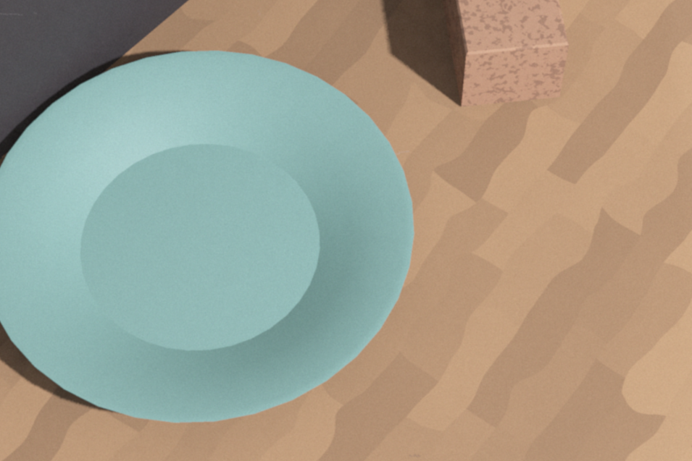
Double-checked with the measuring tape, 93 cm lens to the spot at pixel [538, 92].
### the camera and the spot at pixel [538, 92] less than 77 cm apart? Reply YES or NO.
NO

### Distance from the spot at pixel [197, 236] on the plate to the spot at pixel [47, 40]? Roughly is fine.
around 13 cm

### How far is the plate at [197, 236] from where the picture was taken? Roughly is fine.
around 89 cm

